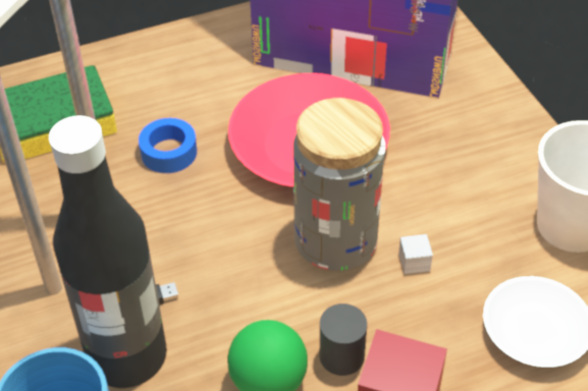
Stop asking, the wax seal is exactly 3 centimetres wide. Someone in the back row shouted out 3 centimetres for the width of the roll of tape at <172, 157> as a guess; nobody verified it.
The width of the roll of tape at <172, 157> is 5 centimetres.
